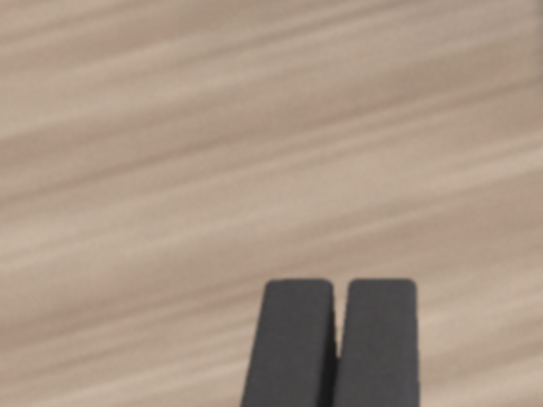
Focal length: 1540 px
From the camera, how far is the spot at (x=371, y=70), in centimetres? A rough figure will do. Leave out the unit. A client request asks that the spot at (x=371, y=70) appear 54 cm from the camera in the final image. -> 24
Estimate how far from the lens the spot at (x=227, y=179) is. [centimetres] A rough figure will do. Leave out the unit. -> 25
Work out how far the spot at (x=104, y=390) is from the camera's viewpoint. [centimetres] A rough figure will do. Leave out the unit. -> 27
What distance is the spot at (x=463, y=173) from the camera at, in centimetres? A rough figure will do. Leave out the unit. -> 25
